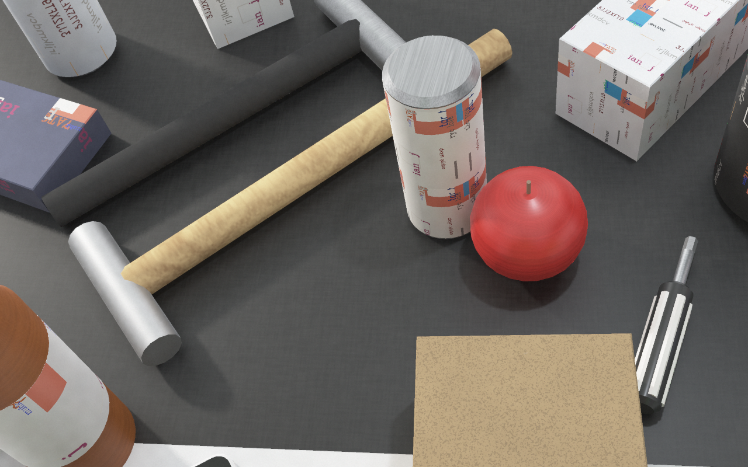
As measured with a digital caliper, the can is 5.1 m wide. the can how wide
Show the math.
5.1 m can't be right, so I'll go by the picture.
Depth ≈ 49.1 cm
Edges: (394, 139), (483, 134)
Apparent size = sqrt((483 - 394)^2 + (139 - 134)^2) = 89 px
Focal length ≈ 870 px
Actual size = depth * apparent size / focal length = 49.1 * 89 / 870 = 5.0 cm
